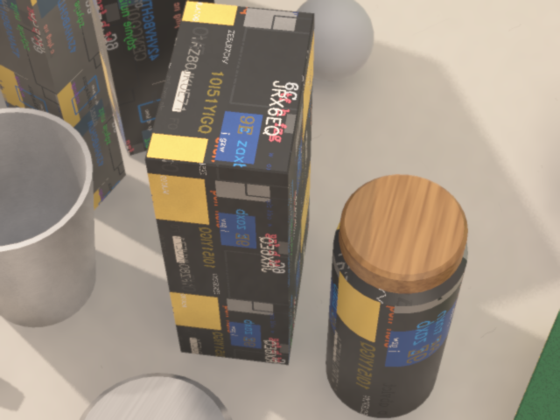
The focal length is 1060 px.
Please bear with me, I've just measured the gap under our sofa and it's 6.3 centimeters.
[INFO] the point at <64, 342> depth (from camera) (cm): 60.3
